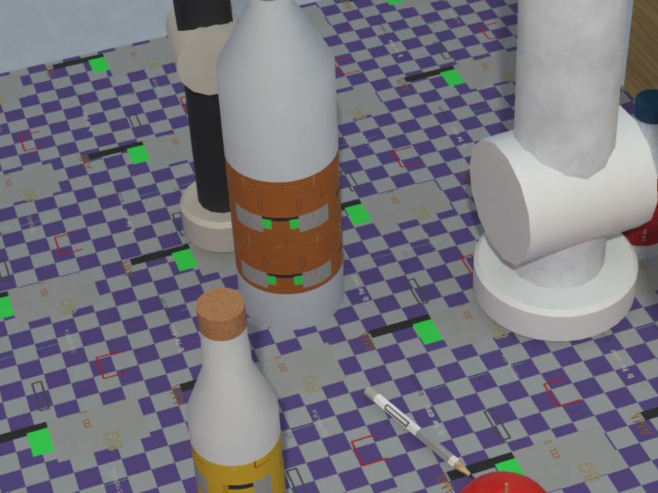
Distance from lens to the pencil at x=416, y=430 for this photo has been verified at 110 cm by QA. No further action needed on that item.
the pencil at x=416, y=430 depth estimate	110 cm
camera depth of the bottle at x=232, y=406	92.2 cm
